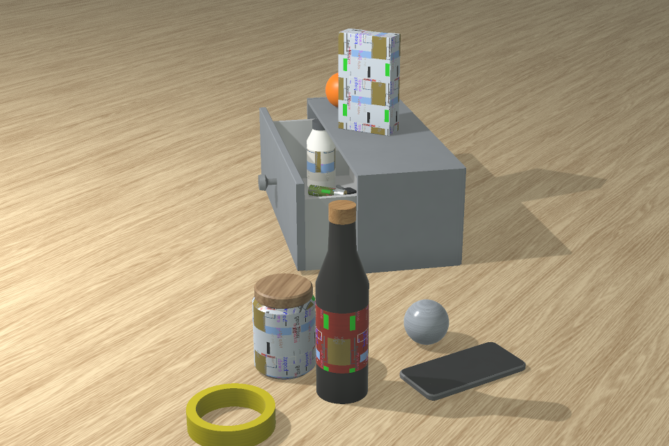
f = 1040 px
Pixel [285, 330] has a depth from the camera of 120 cm.
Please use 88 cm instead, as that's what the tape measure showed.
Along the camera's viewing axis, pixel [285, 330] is 88 cm out.
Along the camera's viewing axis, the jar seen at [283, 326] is 88 cm out.
